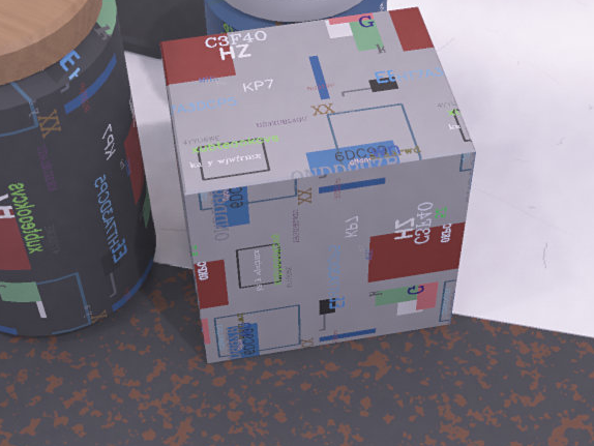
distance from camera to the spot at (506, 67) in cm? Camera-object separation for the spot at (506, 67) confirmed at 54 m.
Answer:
54 m can't be right. It looks like about 54 cm.
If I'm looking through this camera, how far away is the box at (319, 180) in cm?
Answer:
36.7 cm.
